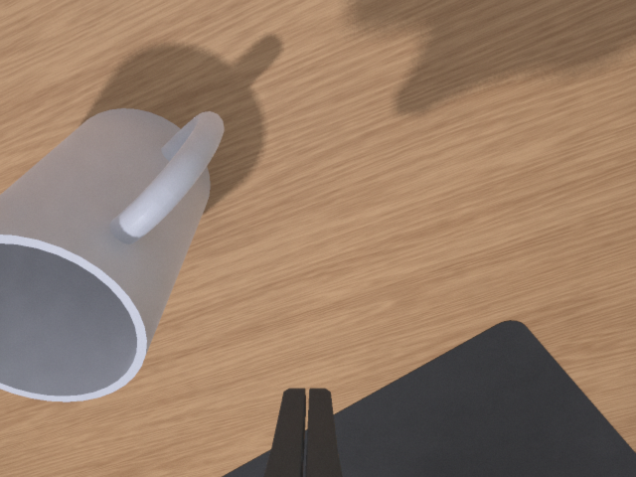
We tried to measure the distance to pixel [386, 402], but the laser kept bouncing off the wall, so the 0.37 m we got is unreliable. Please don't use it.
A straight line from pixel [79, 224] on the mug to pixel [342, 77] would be 0.13 m long.
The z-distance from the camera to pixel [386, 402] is 0.34 m.
